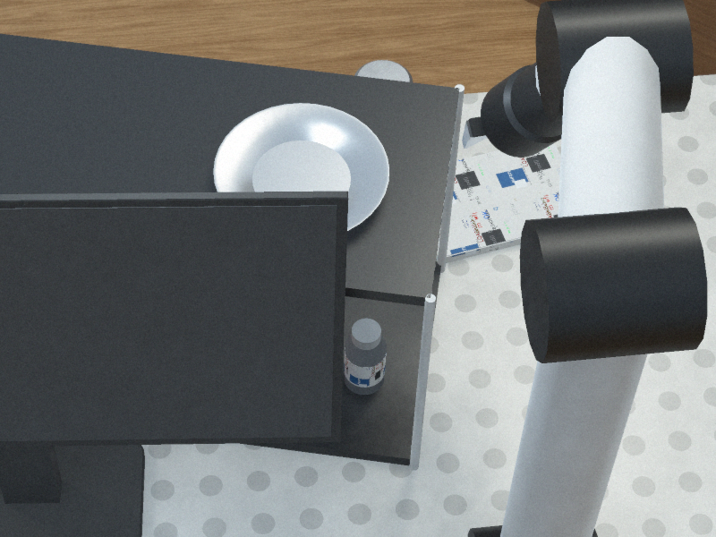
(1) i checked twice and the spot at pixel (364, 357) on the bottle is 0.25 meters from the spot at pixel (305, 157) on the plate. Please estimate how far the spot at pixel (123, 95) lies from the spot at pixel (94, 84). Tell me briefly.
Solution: It comes to 0.03 meters.
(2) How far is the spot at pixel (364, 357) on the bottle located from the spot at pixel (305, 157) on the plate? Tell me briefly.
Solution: Straight line: 0.25 meters.
